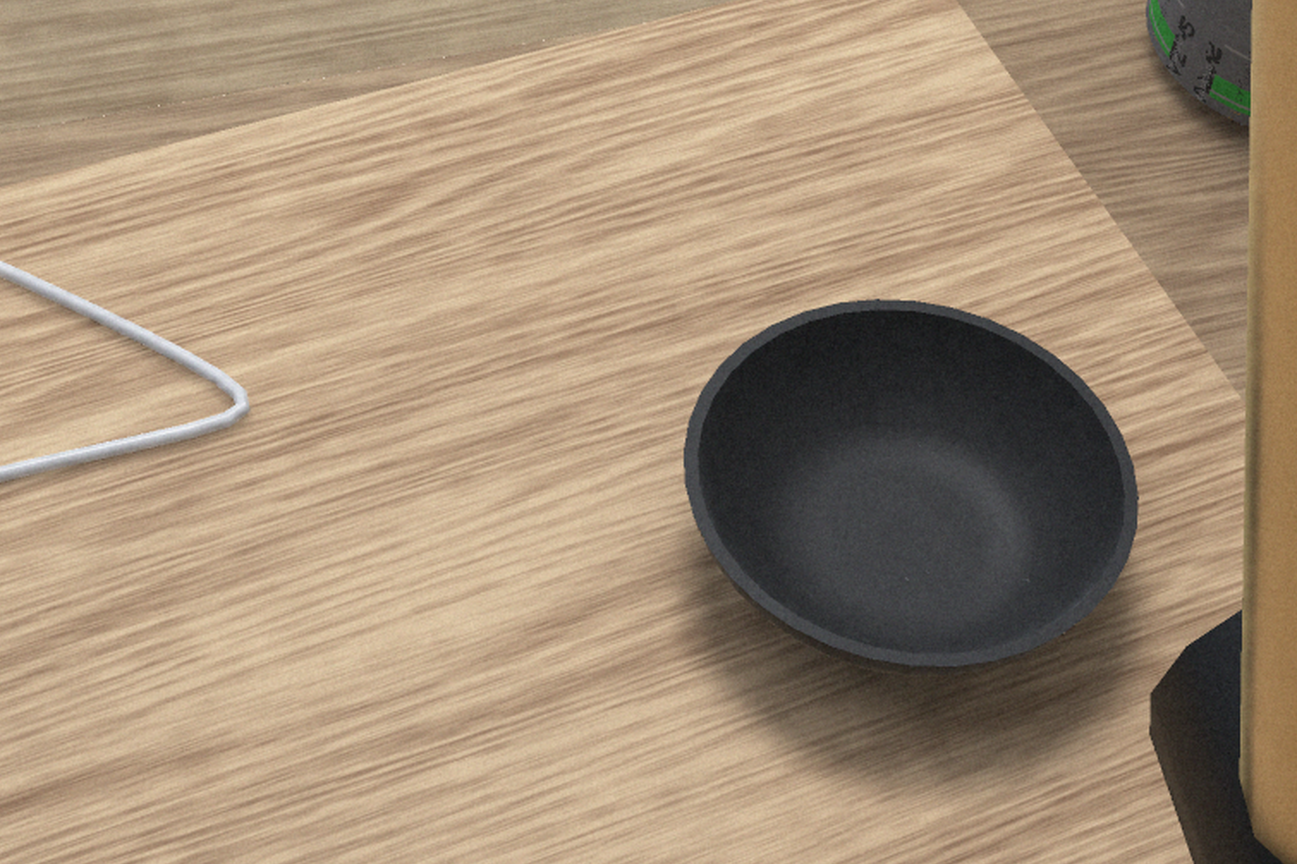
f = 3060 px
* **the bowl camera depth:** 67 cm
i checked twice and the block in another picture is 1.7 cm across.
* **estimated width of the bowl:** 10 cm
